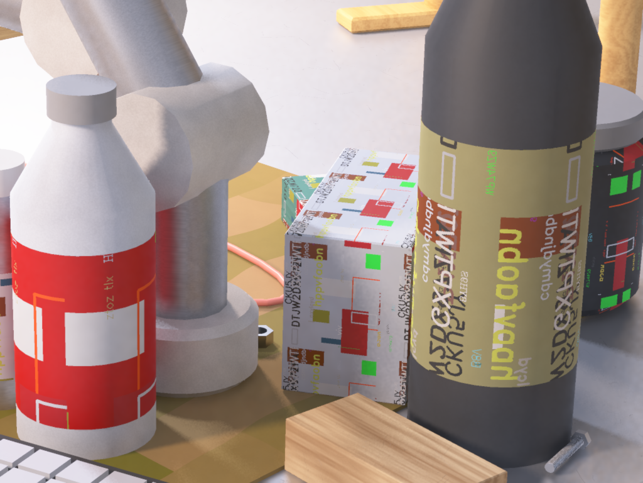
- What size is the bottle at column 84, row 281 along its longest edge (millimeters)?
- approx. 169 mm
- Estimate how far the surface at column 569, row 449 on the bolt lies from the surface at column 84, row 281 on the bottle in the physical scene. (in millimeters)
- approx. 230 mm
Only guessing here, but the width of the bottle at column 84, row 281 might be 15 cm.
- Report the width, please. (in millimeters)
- approx. 62 mm
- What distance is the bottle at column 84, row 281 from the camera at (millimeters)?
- approx. 897 mm
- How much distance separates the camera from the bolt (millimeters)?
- approx. 942 mm
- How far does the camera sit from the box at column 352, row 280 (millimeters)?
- approx. 970 mm
